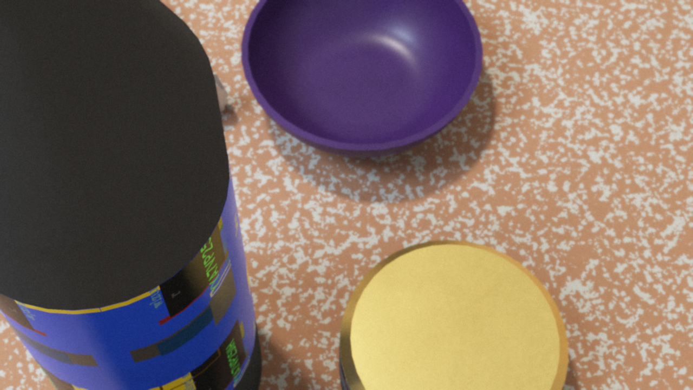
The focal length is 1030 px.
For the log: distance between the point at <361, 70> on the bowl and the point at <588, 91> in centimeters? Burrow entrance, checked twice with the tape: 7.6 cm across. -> 10.5 cm
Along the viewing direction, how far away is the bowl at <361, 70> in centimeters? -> 47.5 cm
